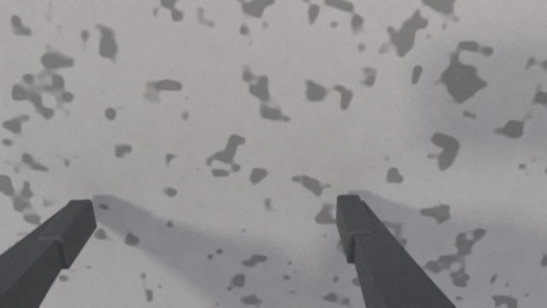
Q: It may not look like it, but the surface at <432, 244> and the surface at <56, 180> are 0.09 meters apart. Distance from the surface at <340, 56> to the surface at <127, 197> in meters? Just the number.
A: 0.06
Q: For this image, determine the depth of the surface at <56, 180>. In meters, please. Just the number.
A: 0.1
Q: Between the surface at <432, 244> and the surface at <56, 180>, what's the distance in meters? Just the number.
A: 0.09
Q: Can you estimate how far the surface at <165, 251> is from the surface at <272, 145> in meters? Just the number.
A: 0.04
